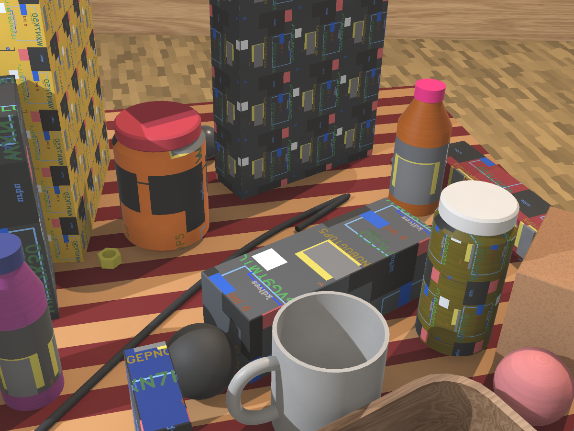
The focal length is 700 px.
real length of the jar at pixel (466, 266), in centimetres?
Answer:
14 centimeters
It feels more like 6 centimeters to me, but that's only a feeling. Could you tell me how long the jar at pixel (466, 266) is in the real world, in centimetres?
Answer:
14 centimeters
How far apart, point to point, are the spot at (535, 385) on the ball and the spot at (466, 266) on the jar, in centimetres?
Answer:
10 centimeters
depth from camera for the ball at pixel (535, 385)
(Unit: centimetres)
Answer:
49 centimeters
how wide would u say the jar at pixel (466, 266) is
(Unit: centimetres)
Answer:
6 centimeters
